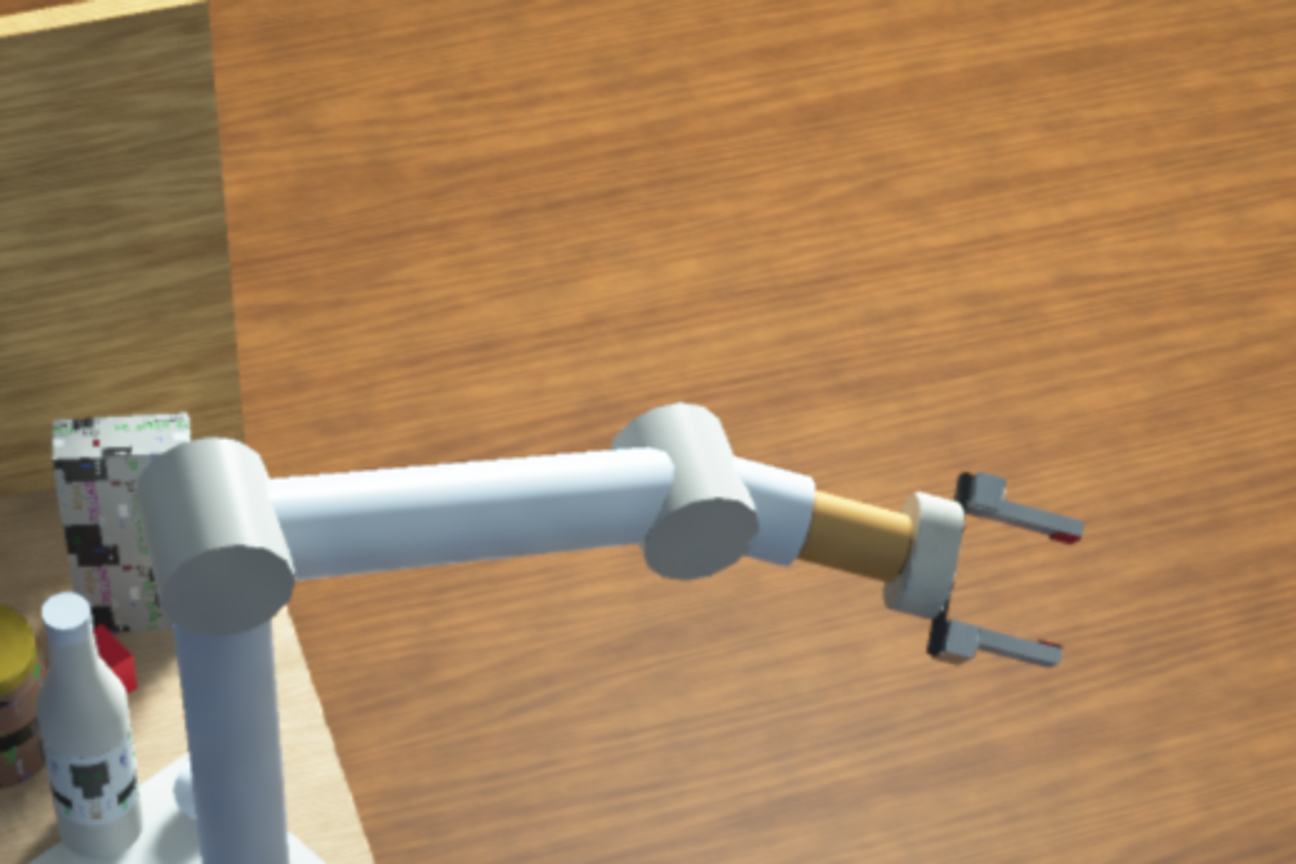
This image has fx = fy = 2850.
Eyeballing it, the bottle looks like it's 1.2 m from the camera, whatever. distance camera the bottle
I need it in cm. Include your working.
Real size ~ 5.9 cm
Endpoints: (40, 734), (128, 717)
Size in the image = sqrt((128 - 40)**2 + (734 - 717)**2) = 90 px
Distance from the camera = focal length * real size / size in the image = 2850 * 5.9 / 90 = 186.8 cm
